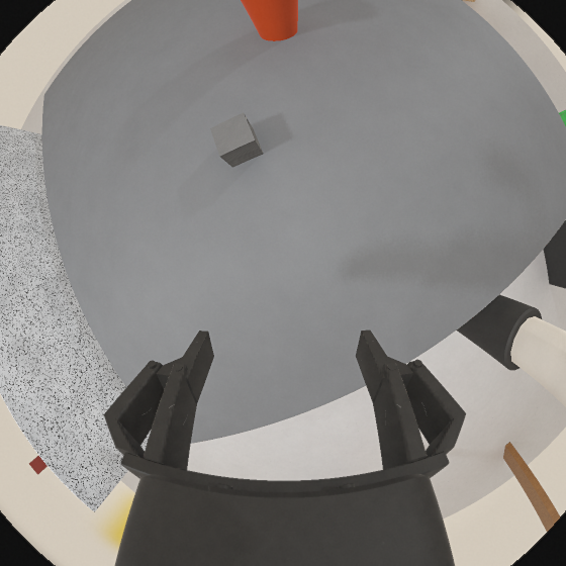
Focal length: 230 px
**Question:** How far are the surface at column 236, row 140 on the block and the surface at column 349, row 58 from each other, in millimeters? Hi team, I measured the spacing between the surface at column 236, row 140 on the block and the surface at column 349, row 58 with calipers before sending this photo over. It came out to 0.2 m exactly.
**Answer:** 200

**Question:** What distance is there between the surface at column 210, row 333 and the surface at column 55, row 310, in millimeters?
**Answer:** 480

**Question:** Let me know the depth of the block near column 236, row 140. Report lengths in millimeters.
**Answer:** 185

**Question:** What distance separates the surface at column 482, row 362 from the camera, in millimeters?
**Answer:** 1096

